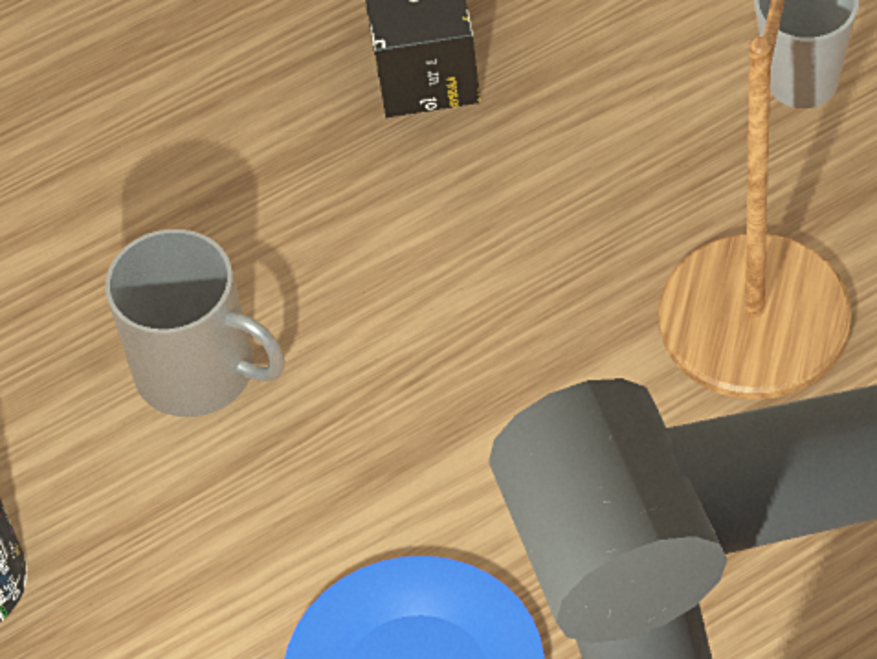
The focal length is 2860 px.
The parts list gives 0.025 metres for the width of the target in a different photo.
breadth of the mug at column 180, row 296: 0.09 metres.
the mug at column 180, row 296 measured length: 0.13 metres.
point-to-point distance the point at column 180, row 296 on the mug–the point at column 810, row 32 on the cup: 0.47 metres.
